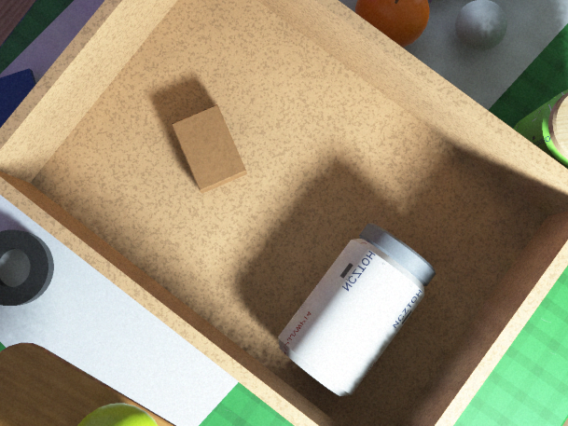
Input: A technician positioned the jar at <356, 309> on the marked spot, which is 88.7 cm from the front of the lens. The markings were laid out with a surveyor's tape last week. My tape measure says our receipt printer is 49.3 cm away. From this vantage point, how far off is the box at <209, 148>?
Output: Around 96.8 cm.
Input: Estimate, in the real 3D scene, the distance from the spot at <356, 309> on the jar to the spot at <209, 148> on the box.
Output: Around 22.4 cm.
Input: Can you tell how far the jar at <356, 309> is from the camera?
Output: 88.7 cm.
